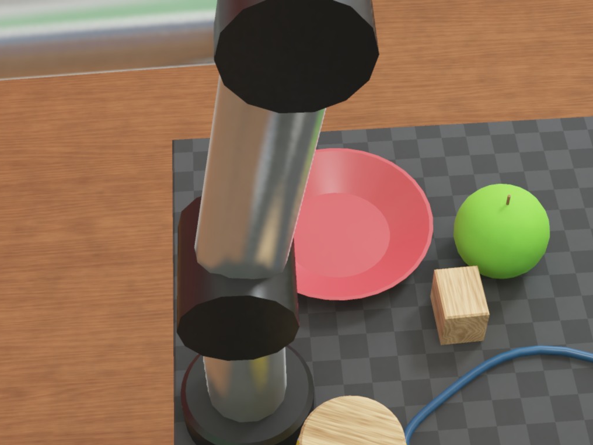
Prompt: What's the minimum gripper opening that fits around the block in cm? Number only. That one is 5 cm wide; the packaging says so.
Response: 5

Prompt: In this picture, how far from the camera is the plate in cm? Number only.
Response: 114

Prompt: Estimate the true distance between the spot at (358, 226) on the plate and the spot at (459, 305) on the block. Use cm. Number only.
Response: 16

